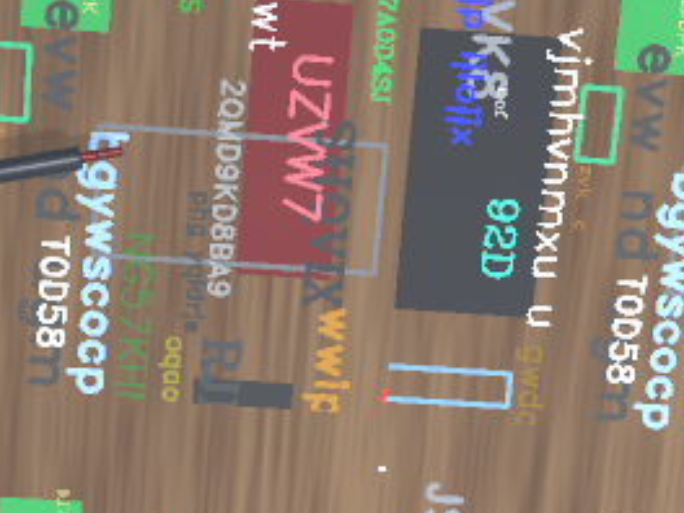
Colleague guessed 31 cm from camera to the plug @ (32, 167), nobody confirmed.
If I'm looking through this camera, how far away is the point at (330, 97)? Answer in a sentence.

Seen from the camera, the point at (330, 97) lies at a depth of 38 cm.

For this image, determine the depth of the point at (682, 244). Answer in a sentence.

The camera sees the point at (682, 244) at a depth of 40 cm.

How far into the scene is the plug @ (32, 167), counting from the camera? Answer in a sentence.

Seen from the camera, the plug @ (32, 167) lies at a depth of 37 cm.

